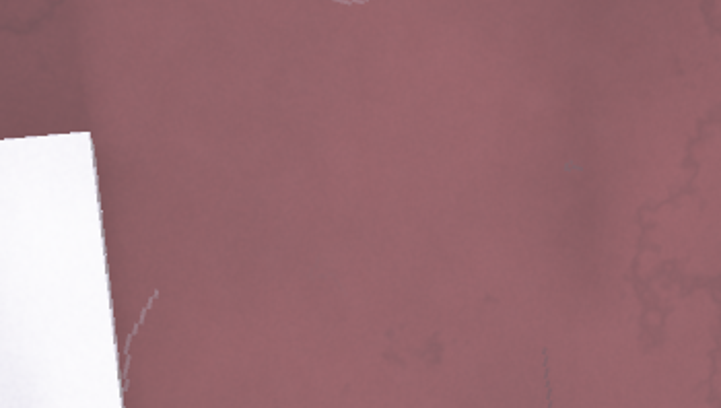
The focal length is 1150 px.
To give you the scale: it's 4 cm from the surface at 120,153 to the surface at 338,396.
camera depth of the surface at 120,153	14 cm
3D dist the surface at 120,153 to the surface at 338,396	4 cm
